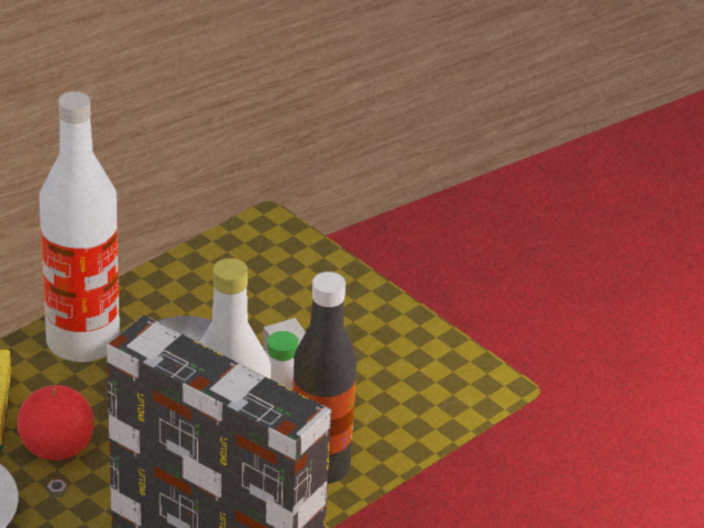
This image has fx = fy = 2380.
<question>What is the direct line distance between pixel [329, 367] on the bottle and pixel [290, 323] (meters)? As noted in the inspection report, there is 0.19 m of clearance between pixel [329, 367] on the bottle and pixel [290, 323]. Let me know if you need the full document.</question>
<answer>0.19</answer>
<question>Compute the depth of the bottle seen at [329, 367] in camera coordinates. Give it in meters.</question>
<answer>1.98</answer>
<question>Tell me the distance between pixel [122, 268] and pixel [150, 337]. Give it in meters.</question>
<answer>1.53</answer>
